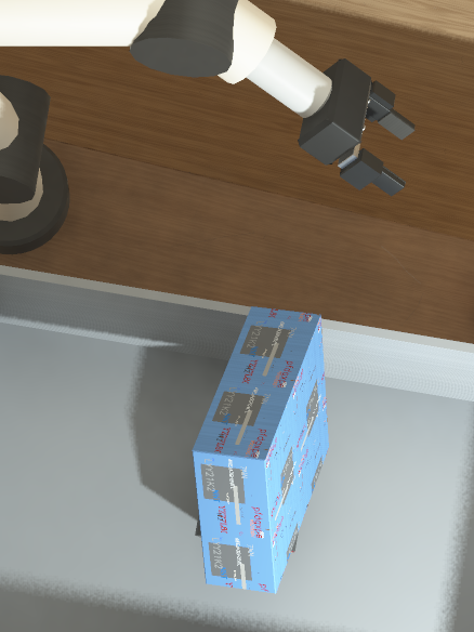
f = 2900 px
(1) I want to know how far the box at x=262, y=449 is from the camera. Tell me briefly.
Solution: Around 2.43 m.
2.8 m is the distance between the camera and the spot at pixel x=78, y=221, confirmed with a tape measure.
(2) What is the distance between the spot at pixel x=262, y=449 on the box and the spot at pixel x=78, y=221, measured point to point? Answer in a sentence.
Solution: It comes to 0.48 m.
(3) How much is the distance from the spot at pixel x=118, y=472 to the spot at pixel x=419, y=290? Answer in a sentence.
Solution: I get 0.34 m.
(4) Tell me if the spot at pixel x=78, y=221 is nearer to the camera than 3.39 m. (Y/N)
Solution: Y
